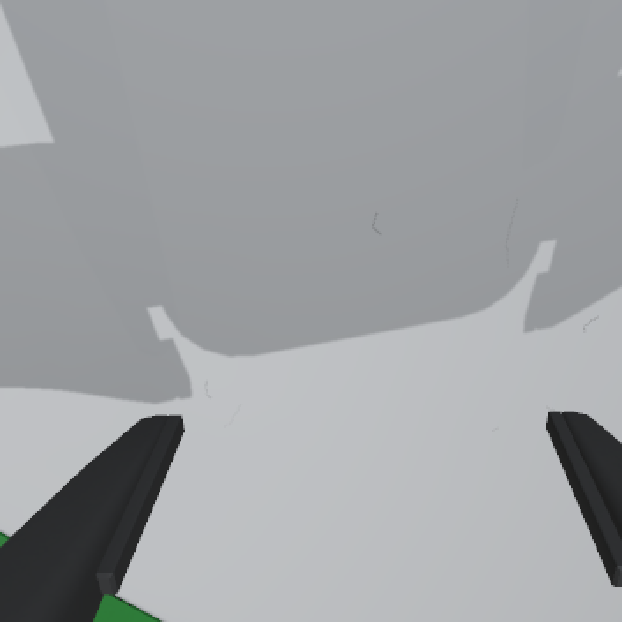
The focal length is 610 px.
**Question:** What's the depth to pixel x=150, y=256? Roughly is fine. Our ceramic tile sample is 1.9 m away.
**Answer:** 0.11 m

